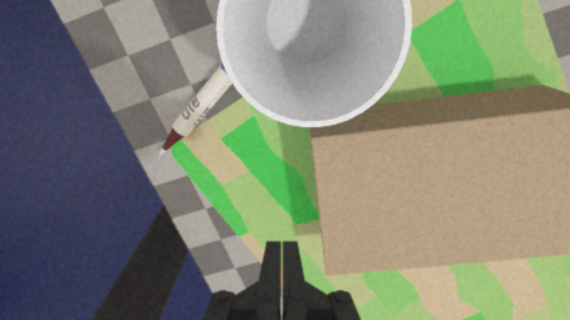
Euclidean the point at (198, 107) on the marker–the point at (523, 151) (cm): 23
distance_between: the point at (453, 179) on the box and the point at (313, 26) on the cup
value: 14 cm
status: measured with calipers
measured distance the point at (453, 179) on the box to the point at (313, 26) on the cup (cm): 14
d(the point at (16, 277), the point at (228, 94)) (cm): 160.8
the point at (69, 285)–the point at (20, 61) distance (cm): 86.9
